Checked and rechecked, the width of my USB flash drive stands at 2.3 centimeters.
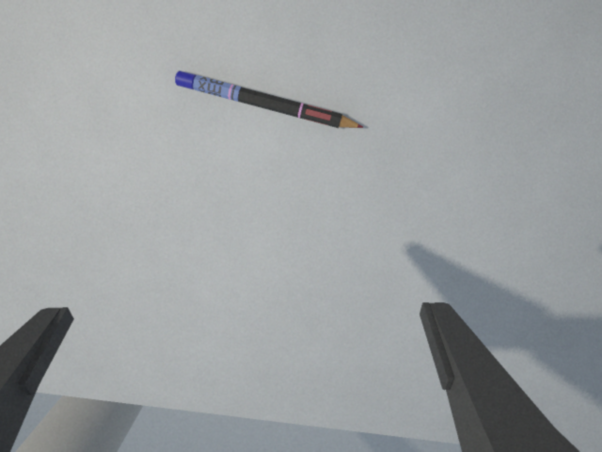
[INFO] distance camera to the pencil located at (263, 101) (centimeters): 26.8
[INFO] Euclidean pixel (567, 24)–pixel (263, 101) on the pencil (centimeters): 18.7
